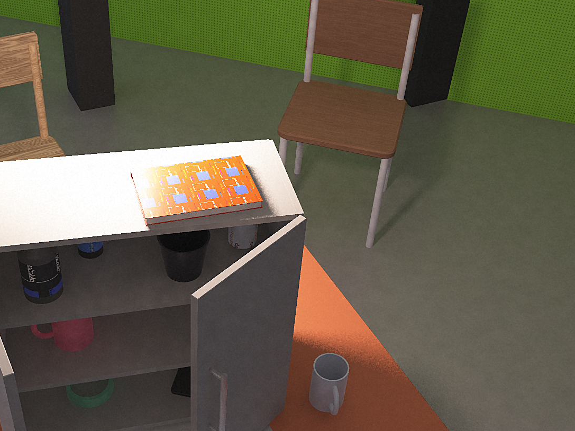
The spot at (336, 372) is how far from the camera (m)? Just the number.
1.64
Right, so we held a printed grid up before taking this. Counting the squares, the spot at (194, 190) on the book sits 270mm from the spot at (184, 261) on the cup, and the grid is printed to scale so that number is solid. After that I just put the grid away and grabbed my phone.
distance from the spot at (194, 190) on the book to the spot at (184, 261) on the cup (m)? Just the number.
0.27
